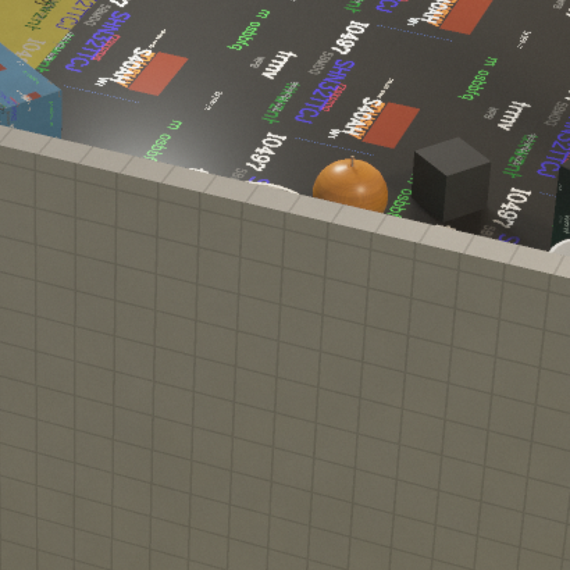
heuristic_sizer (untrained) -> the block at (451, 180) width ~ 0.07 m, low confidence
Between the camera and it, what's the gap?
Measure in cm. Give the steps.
True size ≈ 6.5 cm
Opposite edges: (413, 180), (488, 180)
Apparent size = 488 - 413 = 75 px
Focal length ≈ 2950 px
Depth = focal length · true size / apparent size = 2950 · 6.5 / 75 = 255.7 cm
